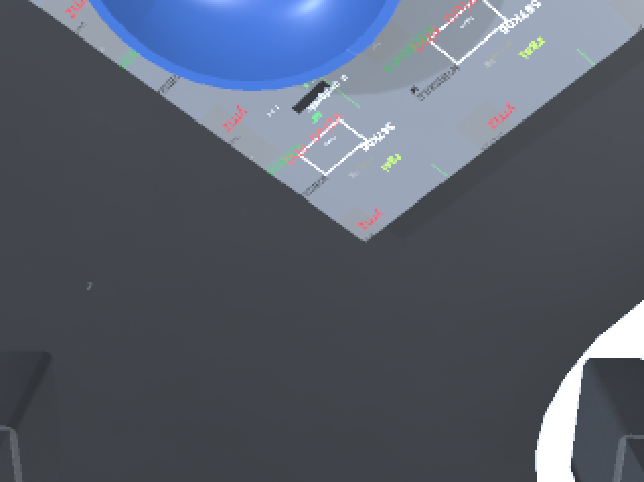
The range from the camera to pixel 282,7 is 28.4 centimeters.
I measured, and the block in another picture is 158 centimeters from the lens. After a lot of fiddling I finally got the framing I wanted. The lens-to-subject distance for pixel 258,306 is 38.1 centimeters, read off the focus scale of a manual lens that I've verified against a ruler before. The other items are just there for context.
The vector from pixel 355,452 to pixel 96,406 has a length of 10.4 centimeters.
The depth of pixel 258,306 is 38.1 centimeters.
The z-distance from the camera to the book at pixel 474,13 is 28.7 centimeters.
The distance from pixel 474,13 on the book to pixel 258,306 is 13.9 centimeters.
